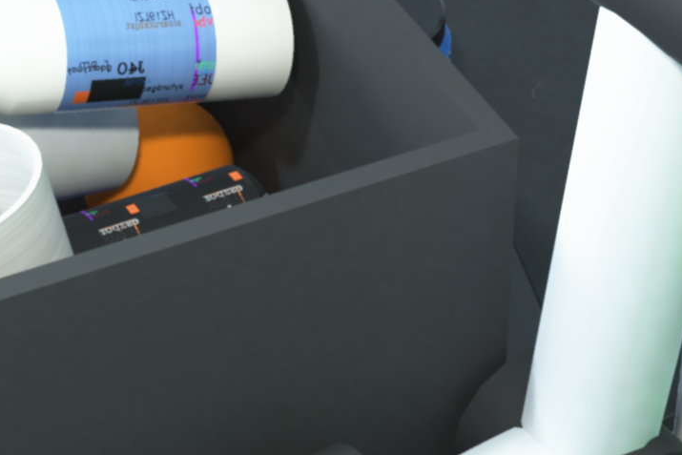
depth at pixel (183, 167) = 124.2 centimeters
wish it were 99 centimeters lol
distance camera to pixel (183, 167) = 124.2 centimeters
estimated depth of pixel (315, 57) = 117.5 centimeters
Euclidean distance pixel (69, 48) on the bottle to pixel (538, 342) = 26 centimeters
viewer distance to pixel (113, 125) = 119.9 centimeters
